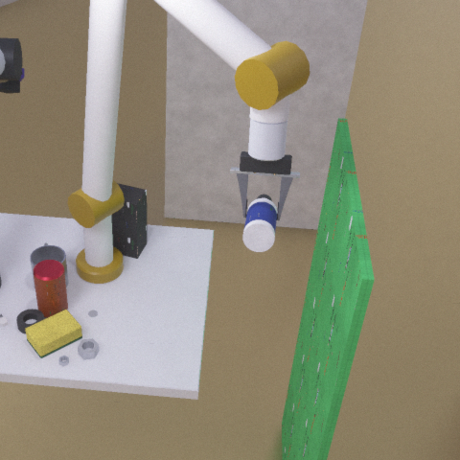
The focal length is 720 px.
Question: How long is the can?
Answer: around 124 millimetres

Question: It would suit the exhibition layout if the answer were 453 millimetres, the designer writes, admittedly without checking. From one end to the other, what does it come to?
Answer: Maybe 124 millimetres.

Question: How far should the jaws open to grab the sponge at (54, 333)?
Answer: Approximately 73 millimetres.

